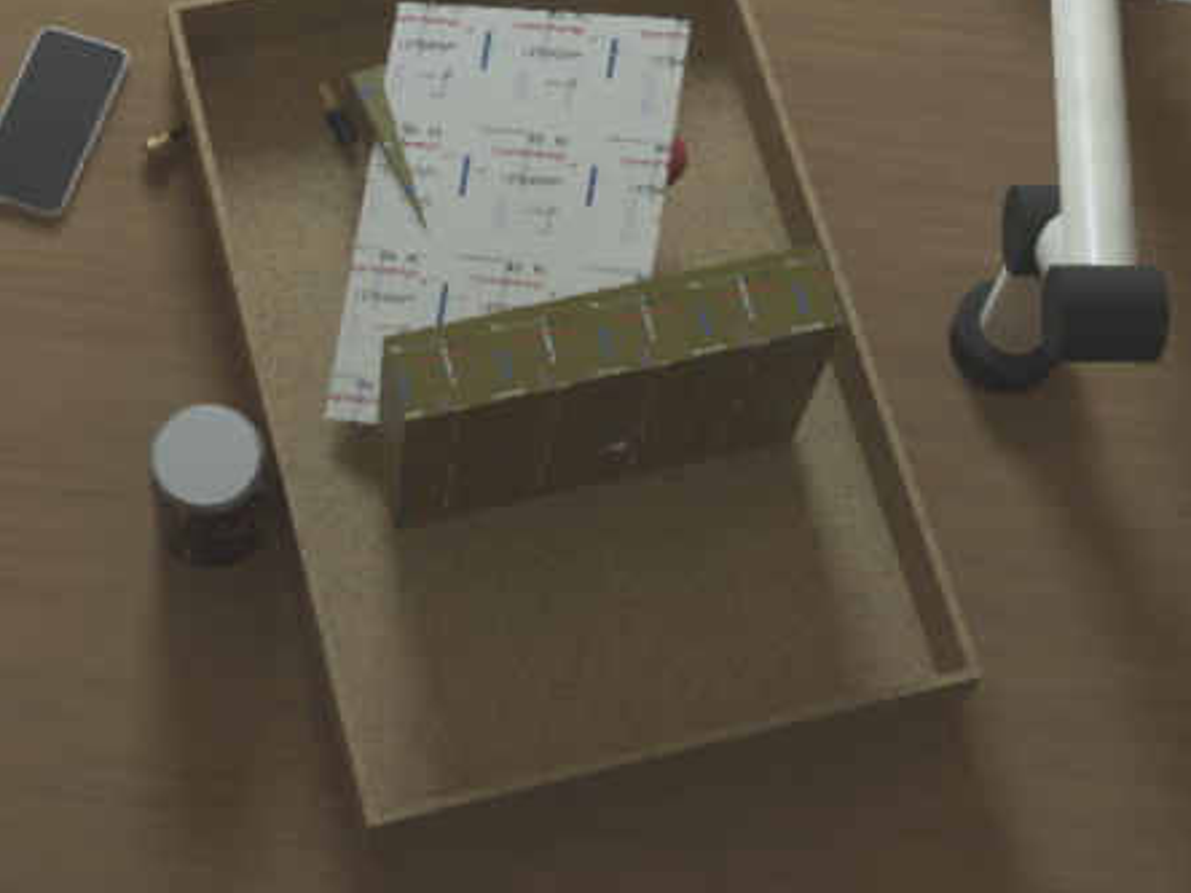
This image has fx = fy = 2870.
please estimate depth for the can Close to 1.81 meters.
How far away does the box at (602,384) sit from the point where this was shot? That's 1.76 meters.
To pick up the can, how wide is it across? 0.07 meters, roughly.
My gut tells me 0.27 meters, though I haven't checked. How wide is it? 0.07 meters, roughly.
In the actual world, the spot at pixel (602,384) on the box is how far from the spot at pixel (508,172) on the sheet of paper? Around 0.23 meters.
